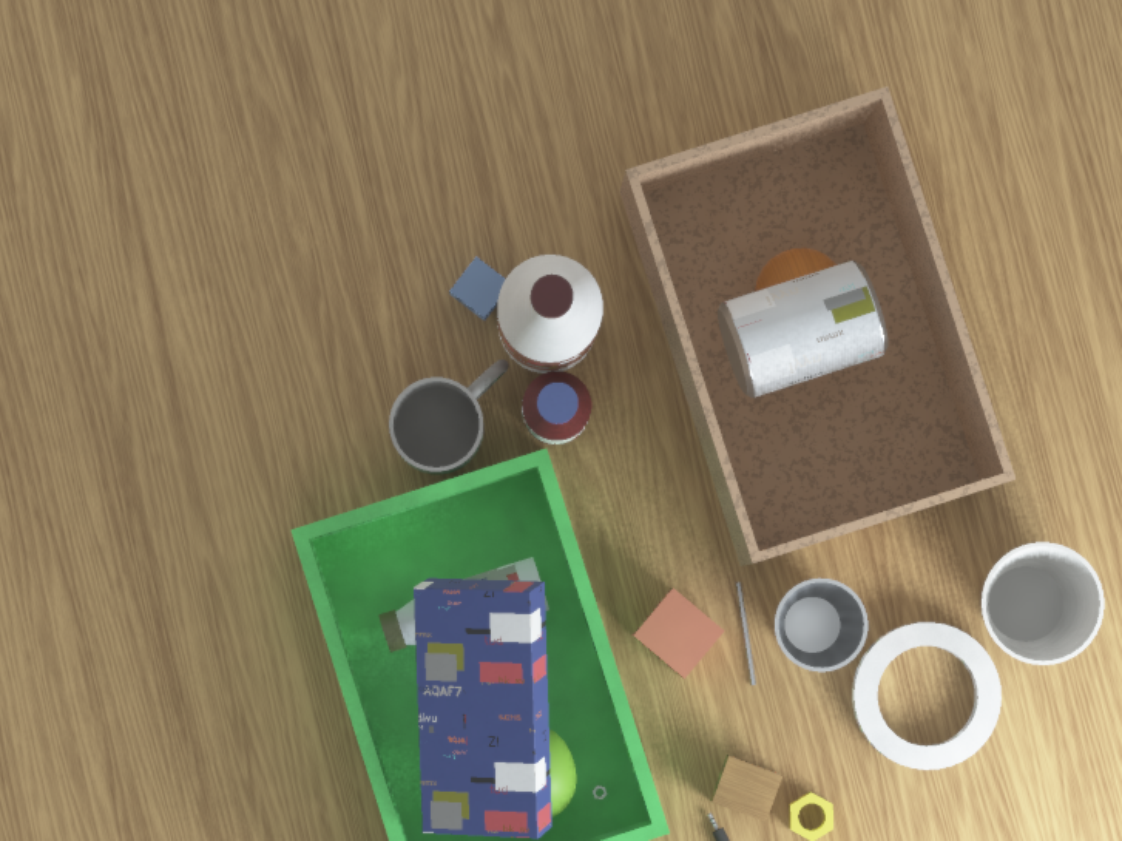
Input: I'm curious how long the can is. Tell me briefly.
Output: close to 12 cm
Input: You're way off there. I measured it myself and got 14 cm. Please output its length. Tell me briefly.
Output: 14 cm.
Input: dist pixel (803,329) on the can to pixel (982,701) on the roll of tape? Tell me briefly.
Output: 39 cm
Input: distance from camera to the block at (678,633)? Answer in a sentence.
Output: The depth is 401 cm.
